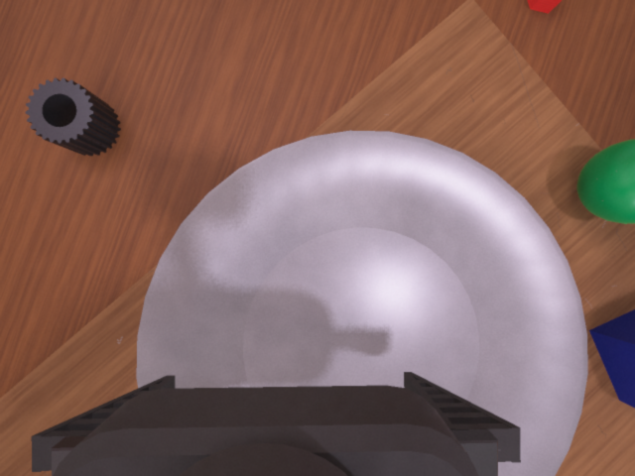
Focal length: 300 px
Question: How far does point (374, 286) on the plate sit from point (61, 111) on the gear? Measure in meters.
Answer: 0.187 m.

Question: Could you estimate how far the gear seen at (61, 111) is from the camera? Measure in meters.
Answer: 0.156 m.

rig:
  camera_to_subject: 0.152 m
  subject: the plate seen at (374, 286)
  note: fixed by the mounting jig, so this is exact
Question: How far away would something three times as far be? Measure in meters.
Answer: 0.456 m.

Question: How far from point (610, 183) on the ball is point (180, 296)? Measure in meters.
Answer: 0.198 m.

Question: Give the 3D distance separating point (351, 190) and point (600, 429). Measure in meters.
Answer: 0.181 m.

